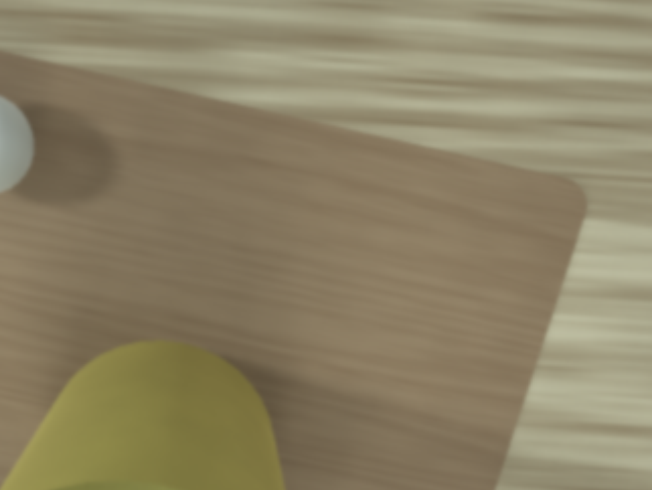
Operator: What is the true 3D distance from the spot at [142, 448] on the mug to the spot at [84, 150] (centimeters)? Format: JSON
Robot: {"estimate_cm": 11.1}
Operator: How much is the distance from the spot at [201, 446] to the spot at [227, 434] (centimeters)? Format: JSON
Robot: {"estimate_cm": 1.7}
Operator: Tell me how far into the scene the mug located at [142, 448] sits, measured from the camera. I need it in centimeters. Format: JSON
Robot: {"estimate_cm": 15}
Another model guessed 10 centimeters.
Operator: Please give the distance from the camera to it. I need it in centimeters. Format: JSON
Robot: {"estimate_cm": 15}
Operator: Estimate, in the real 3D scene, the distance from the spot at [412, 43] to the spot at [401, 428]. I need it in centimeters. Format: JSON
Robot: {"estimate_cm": 11.8}
